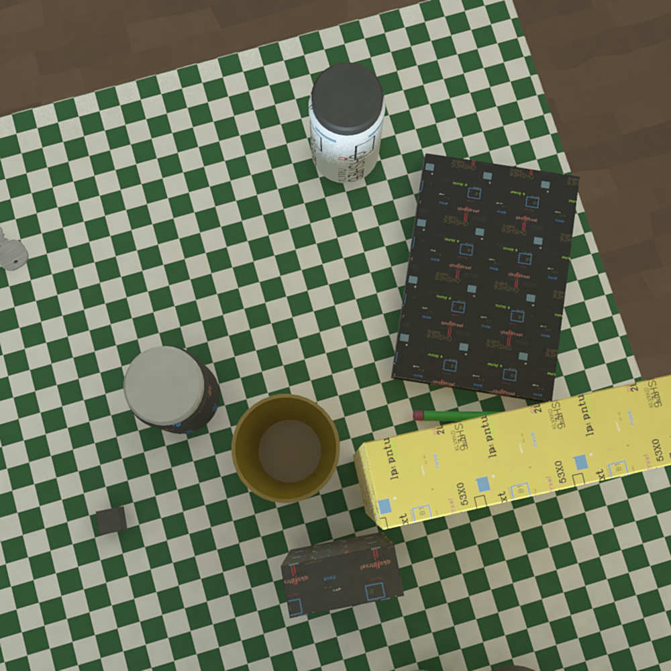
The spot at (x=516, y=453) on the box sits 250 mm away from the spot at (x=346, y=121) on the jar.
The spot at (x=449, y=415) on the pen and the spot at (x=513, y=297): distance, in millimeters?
94 mm
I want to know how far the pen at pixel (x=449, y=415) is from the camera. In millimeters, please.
655 mm
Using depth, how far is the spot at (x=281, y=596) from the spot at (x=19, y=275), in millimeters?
292 mm
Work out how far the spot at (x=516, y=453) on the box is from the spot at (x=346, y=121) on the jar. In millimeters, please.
250 mm
